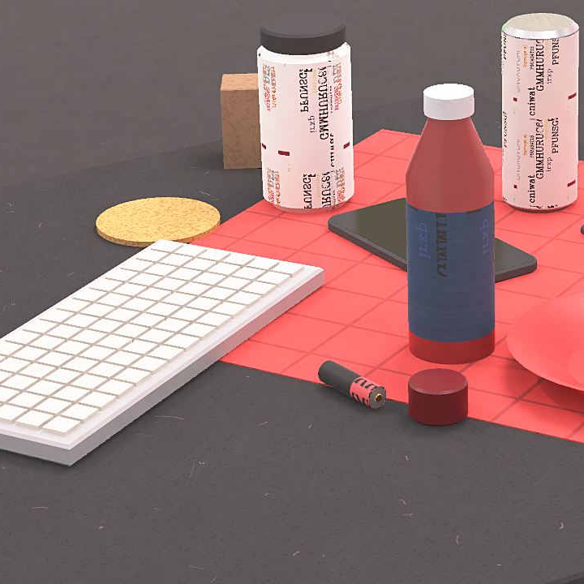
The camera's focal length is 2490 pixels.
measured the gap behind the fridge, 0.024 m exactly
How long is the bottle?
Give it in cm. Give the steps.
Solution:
Depth ≈ 151.5 cm
Edge pixels: (450, 83), (450, 363)
Size in pixels = 363 - 83 = 280 px
Real size = depth * size in pixels / focal length = 151.5 * 280 / 2490 = 17.0 cm
